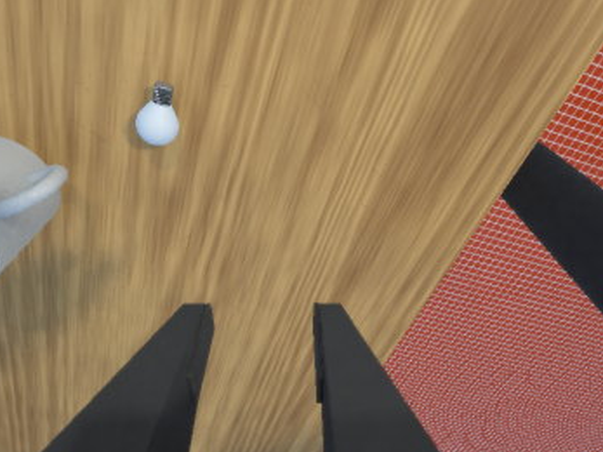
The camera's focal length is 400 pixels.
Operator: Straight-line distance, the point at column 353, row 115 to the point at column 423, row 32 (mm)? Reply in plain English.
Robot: approx 65 mm
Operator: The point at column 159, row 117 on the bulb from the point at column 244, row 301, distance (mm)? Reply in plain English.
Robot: The distance is about 190 mm.
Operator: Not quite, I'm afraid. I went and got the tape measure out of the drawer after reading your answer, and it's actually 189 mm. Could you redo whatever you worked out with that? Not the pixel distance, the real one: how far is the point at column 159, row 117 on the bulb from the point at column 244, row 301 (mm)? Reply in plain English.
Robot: I get 189 mm.
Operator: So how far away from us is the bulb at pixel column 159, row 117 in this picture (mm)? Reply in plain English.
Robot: Depth: 246 mm.
